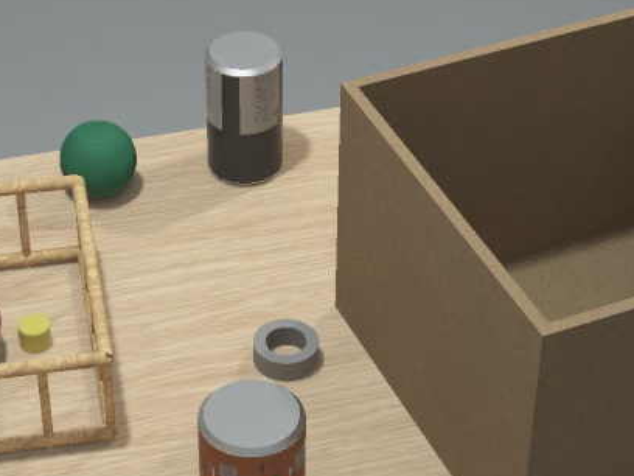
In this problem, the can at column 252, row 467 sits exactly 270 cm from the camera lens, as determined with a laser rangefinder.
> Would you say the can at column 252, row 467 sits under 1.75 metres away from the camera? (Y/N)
N
